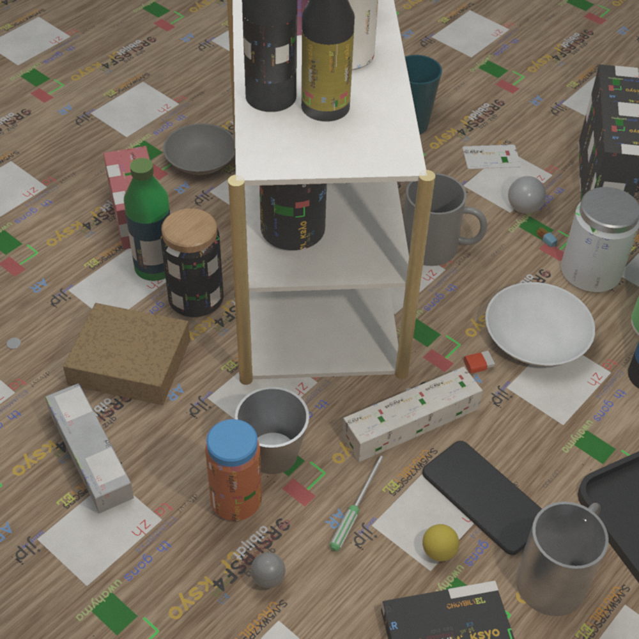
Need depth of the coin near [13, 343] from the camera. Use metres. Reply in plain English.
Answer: About 1.46 meters from the camera.
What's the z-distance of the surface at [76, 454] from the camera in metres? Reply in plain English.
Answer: The camera is 1.3 meters from the surface at [76, 454].
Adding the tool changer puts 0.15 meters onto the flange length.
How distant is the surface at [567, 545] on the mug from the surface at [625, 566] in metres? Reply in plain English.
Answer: They're about 0.08 meters apart.
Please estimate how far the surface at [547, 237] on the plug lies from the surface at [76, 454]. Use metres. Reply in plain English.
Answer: About 0.75 meters.
